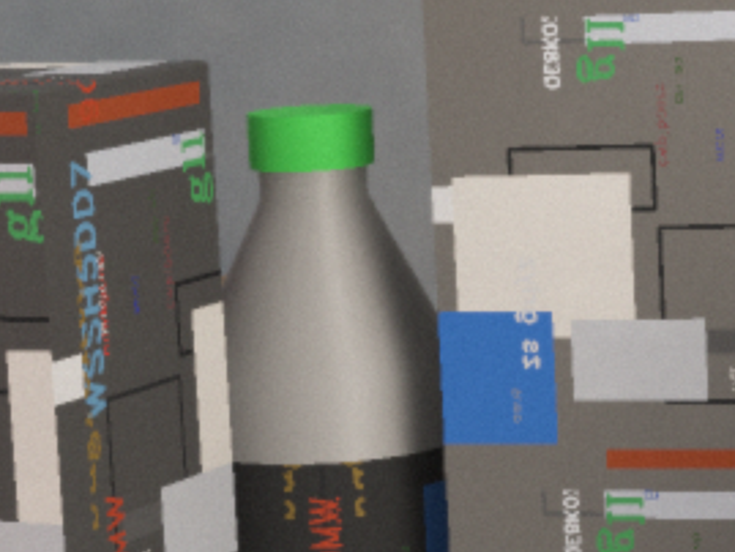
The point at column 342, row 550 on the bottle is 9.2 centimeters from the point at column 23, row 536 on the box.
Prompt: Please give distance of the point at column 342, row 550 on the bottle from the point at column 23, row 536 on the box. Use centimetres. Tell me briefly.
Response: I'll go with the given 9.2 centimeters.

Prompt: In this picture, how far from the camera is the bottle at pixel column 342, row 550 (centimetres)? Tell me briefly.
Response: 85 centimeters from the camera.

